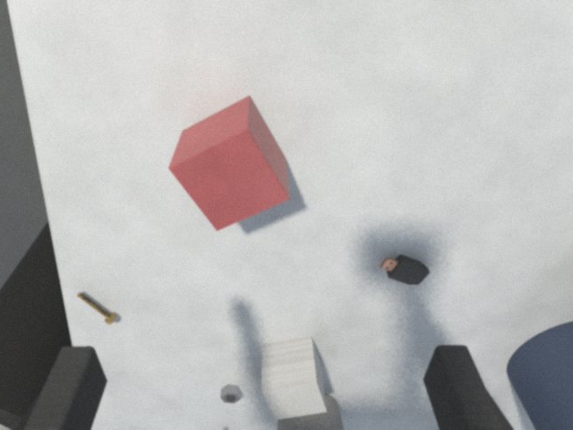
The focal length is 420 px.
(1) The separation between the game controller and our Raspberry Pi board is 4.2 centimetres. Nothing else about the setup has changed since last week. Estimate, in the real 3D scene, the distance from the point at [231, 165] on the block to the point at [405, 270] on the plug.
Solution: around 12.4 centimetres
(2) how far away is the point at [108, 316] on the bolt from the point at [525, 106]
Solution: around 24.4 centimetres
